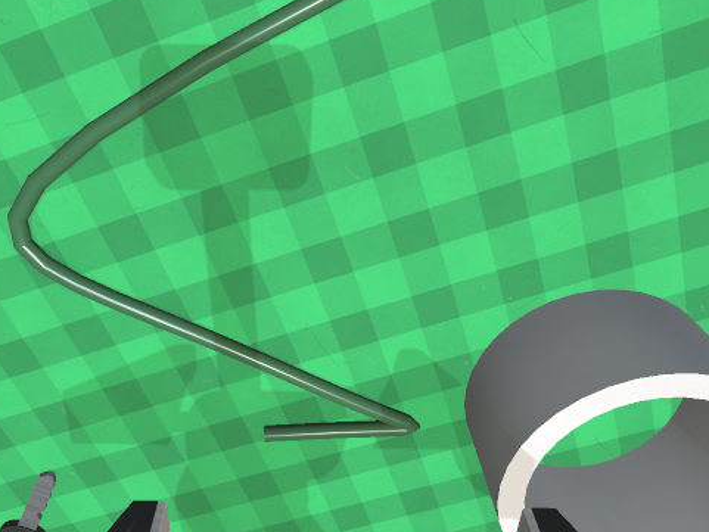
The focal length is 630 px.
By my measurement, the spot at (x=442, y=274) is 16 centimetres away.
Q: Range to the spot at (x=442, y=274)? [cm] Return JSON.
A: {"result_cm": 16}
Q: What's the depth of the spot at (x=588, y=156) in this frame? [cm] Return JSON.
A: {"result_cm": 14.8}
